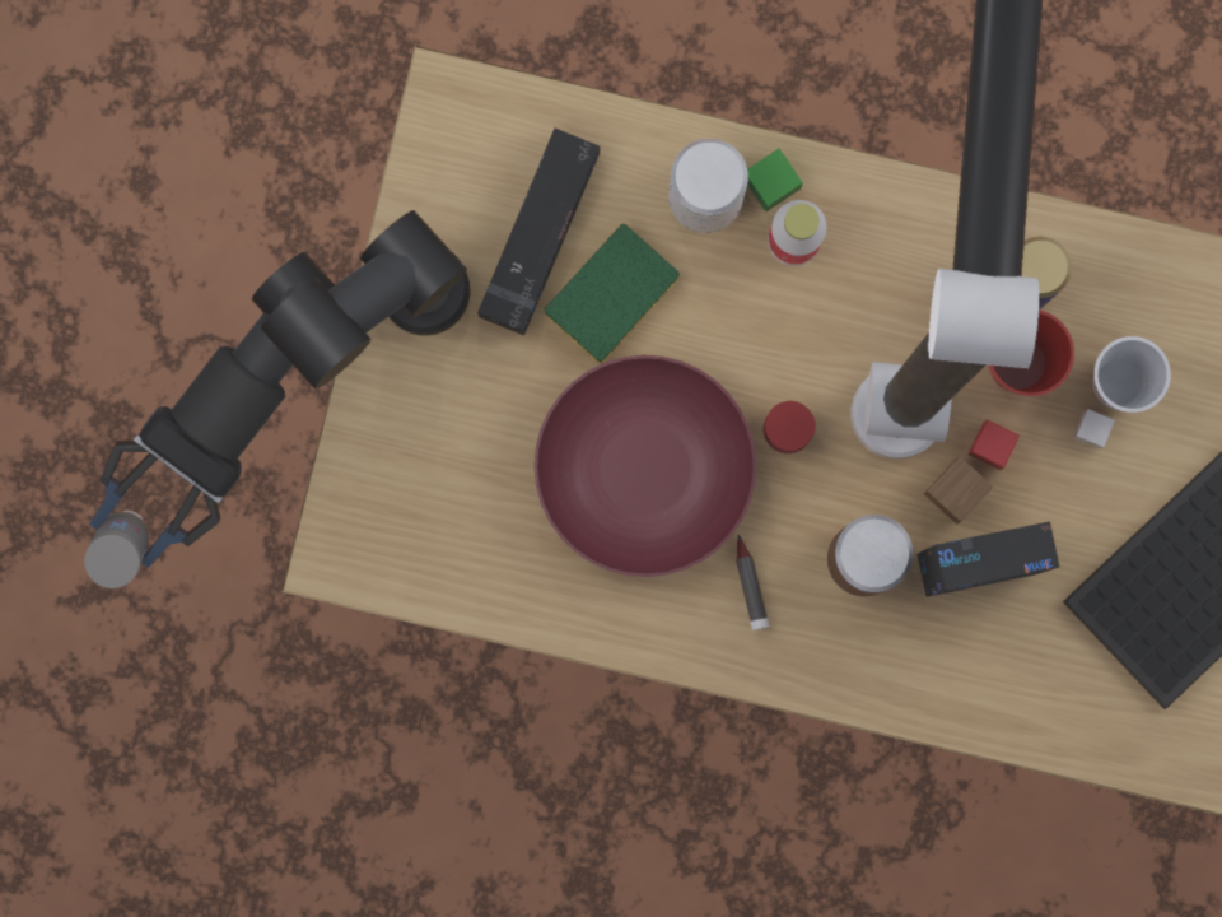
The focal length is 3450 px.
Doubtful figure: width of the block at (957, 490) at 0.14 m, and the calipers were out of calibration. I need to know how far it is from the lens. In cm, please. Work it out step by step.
Physical span ≈ 4.6 cm
Edges: (940, 509), (975, 471)
Span in the image = √((975 − 940)² + (509 − 471)²) = 52 px
Distance from the camera = focal length × physical span / span in the image = 3450 × 4.6 / 52 = 305.2 cm
